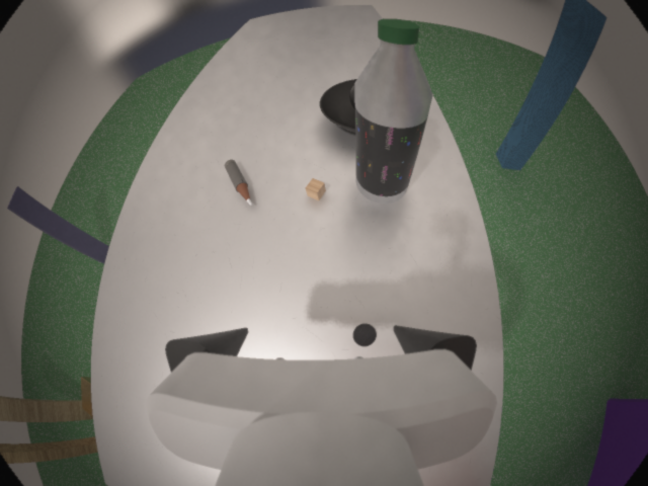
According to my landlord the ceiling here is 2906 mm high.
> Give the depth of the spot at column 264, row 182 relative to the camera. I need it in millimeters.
It's about 314 mm away.
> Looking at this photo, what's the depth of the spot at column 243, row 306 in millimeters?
About 250 mm from the camera.
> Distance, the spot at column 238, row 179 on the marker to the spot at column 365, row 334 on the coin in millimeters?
approx 245 mm
